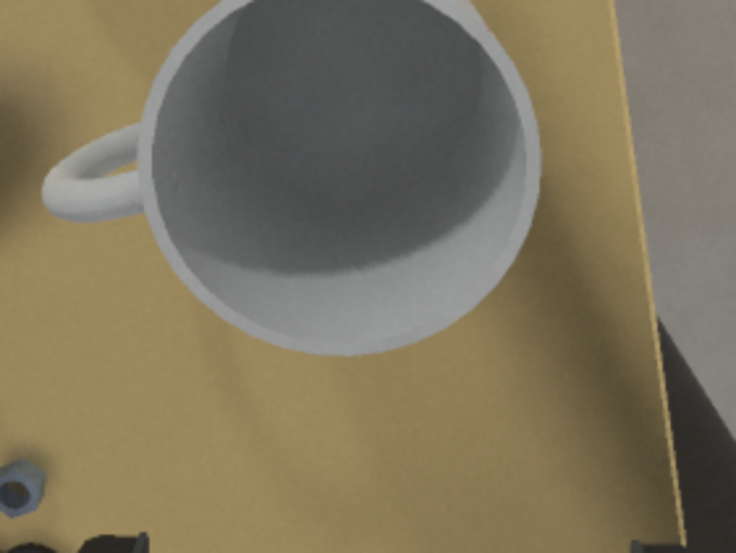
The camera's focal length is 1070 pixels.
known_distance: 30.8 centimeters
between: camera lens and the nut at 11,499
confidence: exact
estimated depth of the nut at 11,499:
30.8 centimeters.
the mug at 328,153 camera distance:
27 centimeters.
